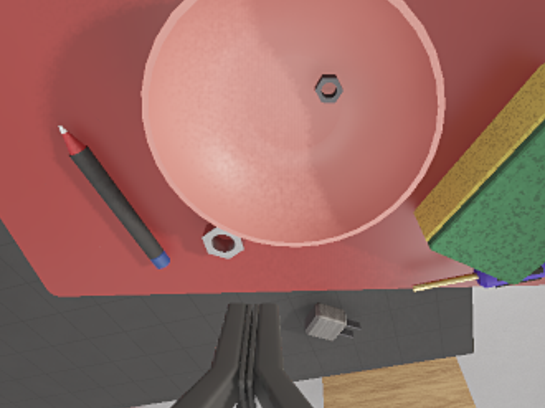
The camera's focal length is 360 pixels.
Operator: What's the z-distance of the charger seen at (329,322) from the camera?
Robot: 286 millimeters
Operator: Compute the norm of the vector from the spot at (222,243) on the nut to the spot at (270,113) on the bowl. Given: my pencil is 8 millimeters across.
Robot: 104 millimeters
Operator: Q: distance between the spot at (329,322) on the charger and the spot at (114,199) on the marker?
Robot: 185 millimeters
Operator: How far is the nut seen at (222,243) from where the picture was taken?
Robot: 258 millimeters
